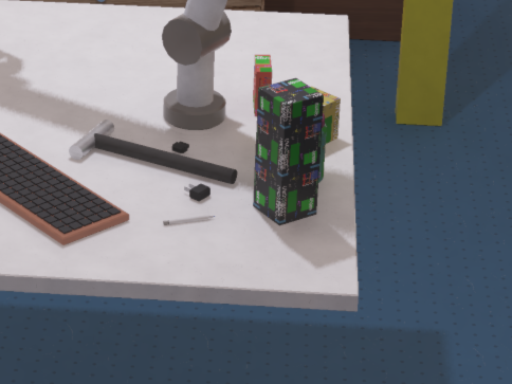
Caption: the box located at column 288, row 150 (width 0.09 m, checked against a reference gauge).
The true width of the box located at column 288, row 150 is 0.09 m.
